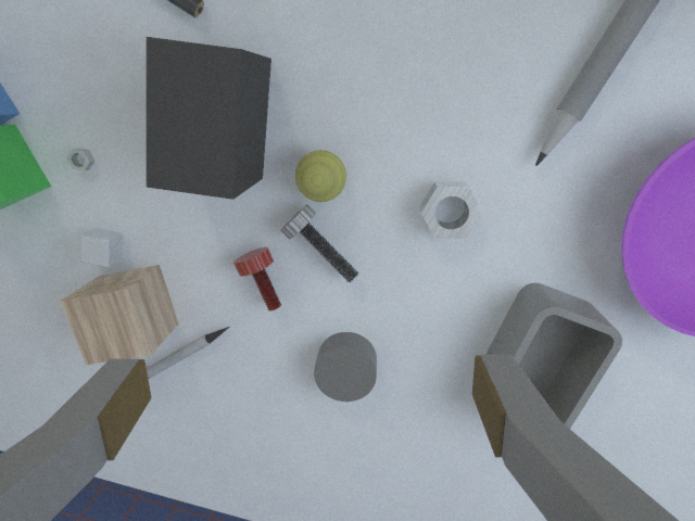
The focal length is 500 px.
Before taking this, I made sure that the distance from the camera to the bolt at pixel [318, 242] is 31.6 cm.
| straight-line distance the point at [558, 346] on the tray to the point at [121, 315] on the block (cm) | 28.5 |
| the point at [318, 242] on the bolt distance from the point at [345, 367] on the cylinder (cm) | 8.7 |
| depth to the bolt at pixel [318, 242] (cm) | 31.6 |
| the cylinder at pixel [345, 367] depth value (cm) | 33.6 |
